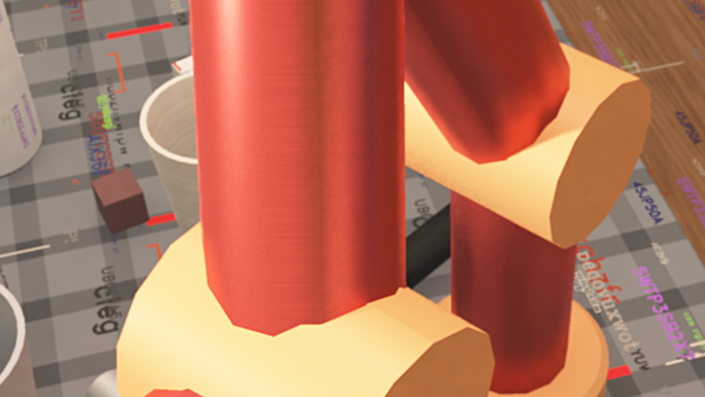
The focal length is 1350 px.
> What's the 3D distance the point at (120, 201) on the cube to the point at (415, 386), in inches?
roughly 17.7 inches
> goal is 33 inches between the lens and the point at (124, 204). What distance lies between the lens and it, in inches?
roughly 31 inches
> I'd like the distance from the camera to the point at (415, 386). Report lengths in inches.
roughly 14.4 inches
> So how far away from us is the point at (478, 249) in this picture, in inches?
roughly 23.3 inches
